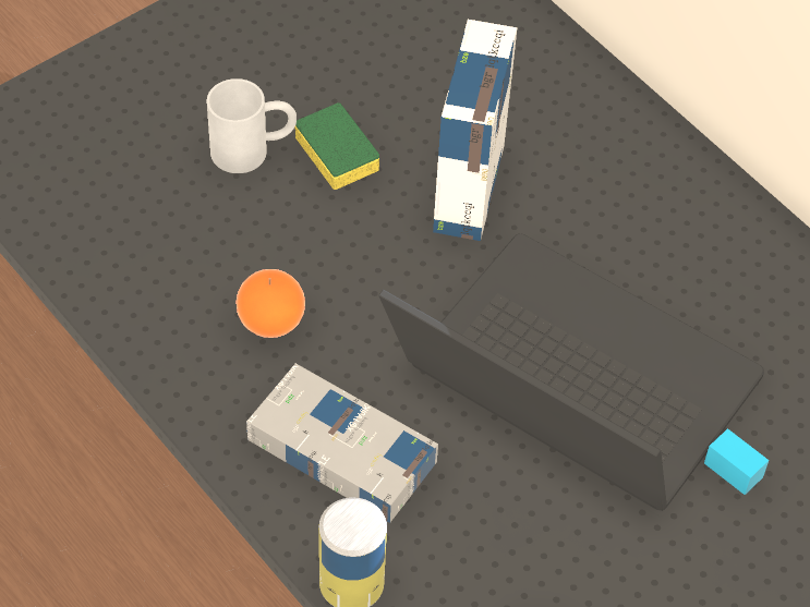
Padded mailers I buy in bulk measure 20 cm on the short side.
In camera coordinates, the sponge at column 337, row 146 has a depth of 234 cm.
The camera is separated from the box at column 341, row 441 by 211 cm.
